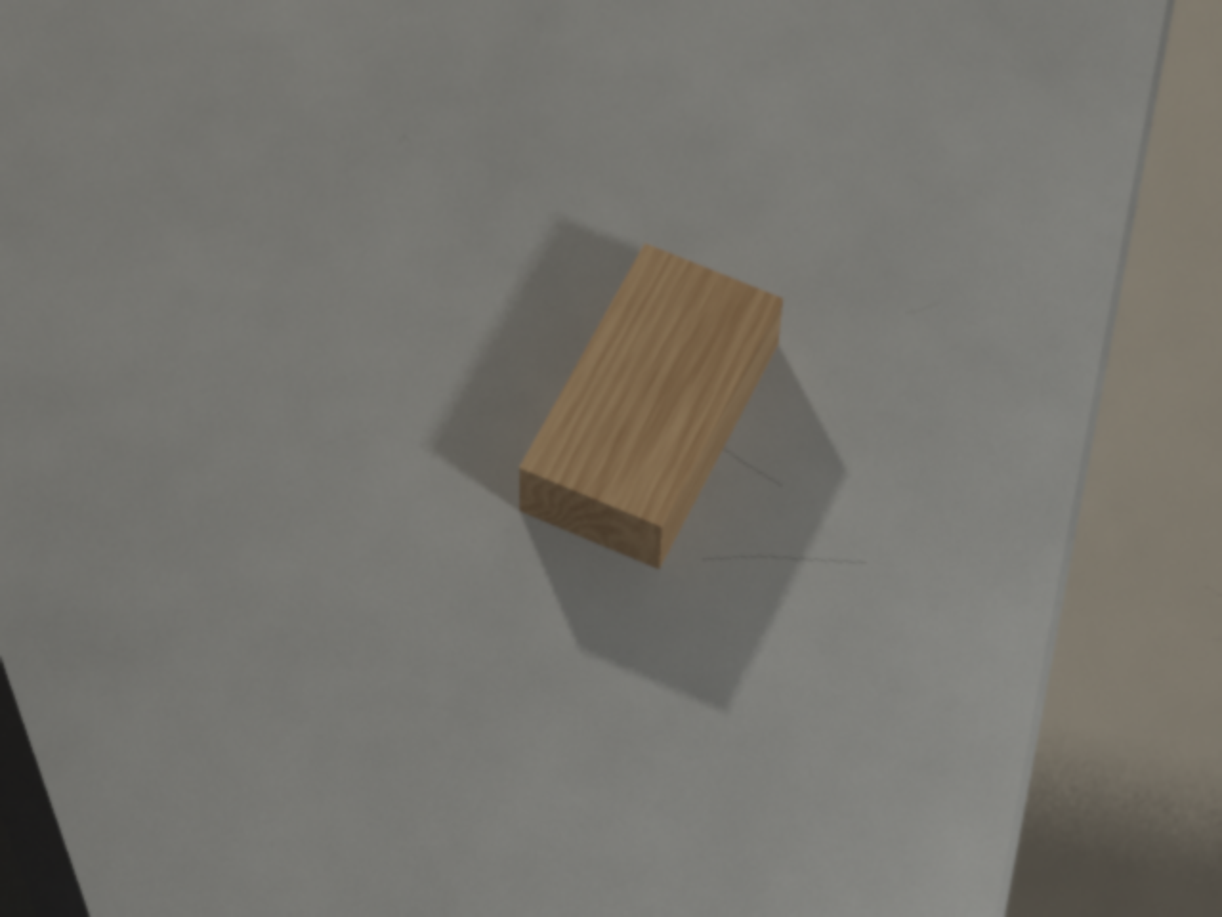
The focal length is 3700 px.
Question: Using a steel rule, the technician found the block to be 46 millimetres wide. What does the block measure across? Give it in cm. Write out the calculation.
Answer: Actual span ~ 4.6 cm (given)
Answer: 4.6 cm
